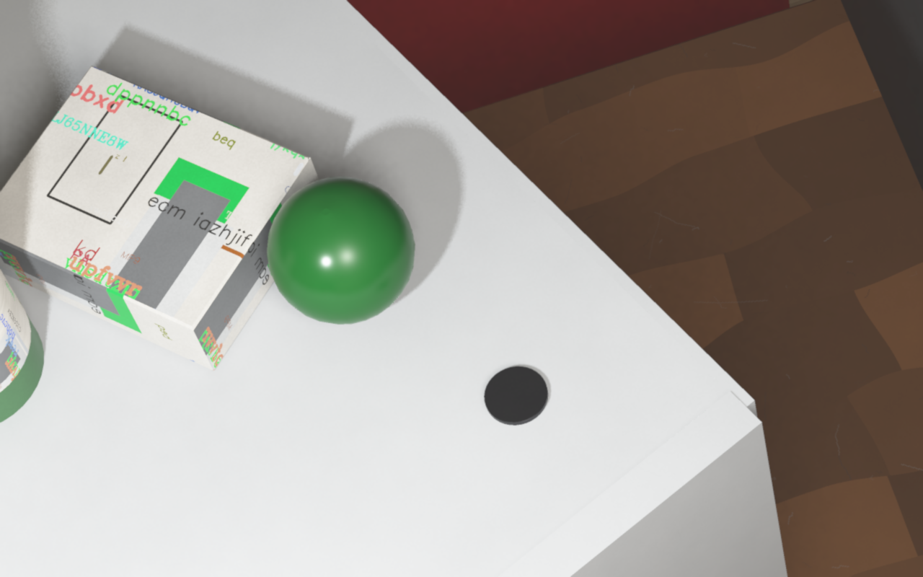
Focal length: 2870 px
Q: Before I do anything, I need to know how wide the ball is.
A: 5 cm
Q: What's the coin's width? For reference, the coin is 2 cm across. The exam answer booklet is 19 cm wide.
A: 2 cm
